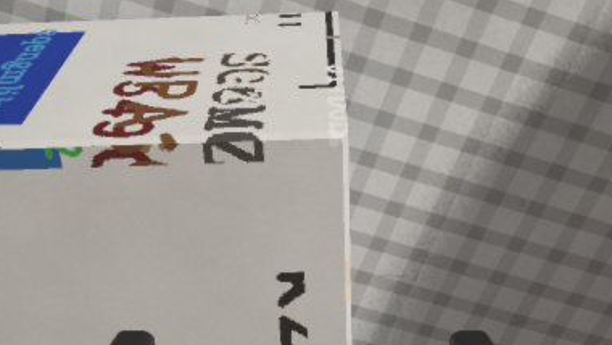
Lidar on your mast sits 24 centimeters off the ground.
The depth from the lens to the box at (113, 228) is 12 centimeters.
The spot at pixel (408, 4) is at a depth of 15.7 centimeters.
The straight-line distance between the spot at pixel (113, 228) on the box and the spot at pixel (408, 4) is 7.2 centimeters.
